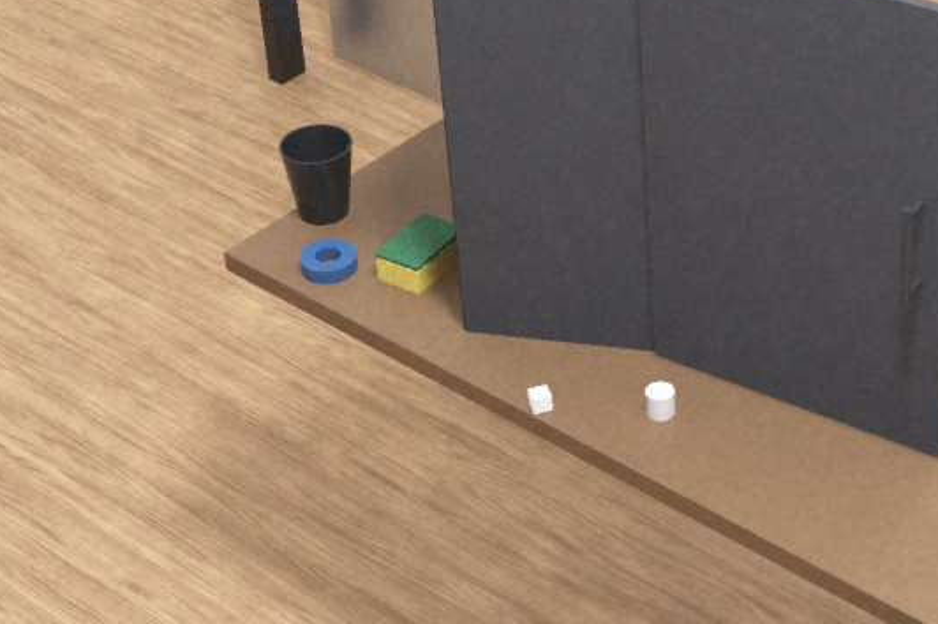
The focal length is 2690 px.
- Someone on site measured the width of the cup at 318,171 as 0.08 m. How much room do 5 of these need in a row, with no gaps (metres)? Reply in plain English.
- That comes to 0.4 m.
